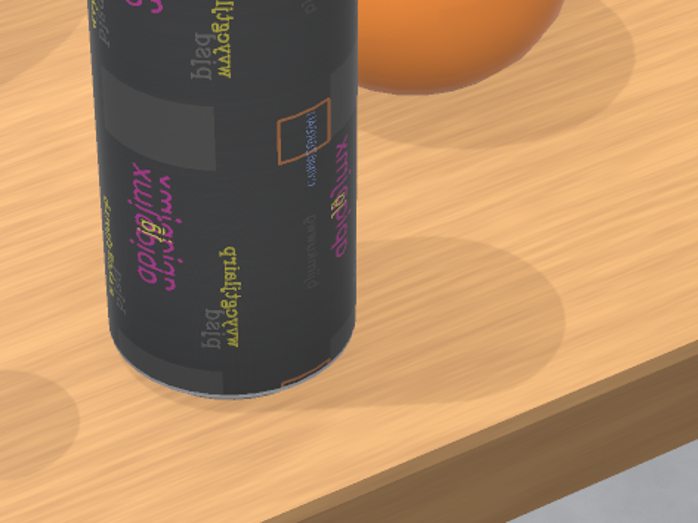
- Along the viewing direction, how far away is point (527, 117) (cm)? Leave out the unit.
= 65.4
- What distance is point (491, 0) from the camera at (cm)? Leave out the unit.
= 62
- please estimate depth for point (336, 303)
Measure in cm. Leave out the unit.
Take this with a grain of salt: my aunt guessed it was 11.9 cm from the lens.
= 56.9
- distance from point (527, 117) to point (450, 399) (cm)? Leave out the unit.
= 10.3
